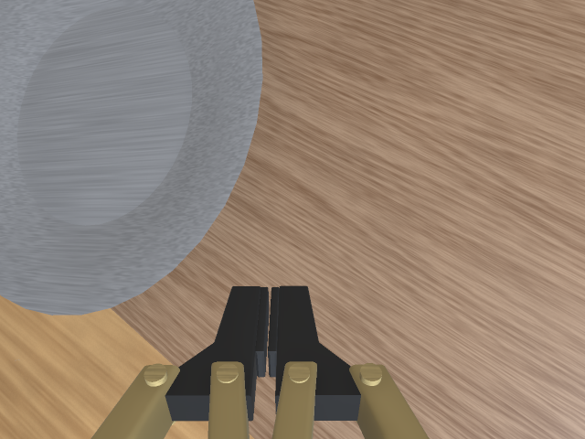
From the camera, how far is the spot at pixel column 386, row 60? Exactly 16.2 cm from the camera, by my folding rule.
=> 16.2 cm
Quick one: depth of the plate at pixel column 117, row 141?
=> 20.2 cm
